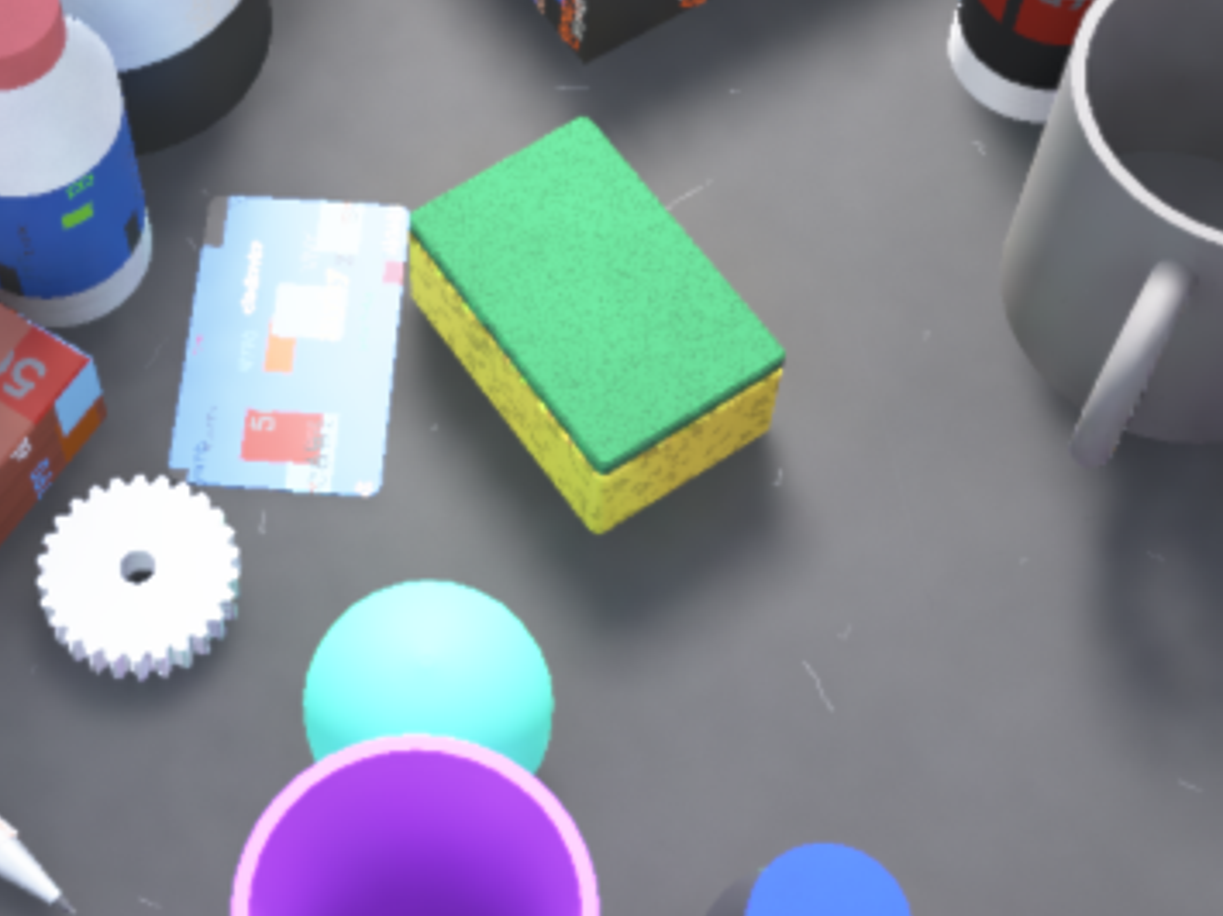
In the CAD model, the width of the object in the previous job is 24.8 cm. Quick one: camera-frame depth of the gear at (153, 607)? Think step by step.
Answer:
Actual size ≈ 4.7 cm
Edge pixels: (51, 616), (231, 539)
Size in the image = √((231 − 51)² + (616 − 539)²) = 196 px
Focal length ≈ 2500 px
Distance = focal length × actual size ÷ size in the image = 2500 × 4.7 ÷ 196 = 59.9 cm
